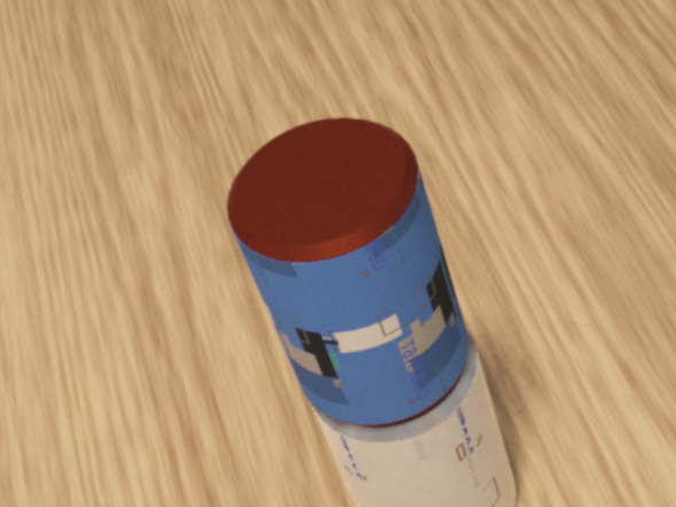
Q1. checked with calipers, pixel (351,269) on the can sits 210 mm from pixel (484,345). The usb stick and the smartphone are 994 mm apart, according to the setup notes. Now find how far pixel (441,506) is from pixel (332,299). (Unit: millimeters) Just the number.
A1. 123

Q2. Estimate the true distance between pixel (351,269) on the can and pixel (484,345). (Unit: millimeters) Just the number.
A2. 210

